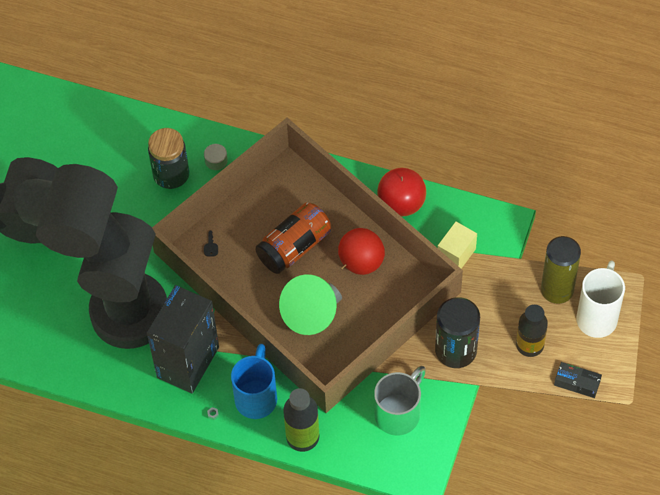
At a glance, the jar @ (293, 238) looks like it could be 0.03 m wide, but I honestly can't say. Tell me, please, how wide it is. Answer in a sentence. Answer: The width of the jar @ (293, 238) is 0.06 m.
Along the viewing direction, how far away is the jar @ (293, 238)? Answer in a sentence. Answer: In camera coordinates, the jar @ (293, 238) has a depth of 3.19 m.
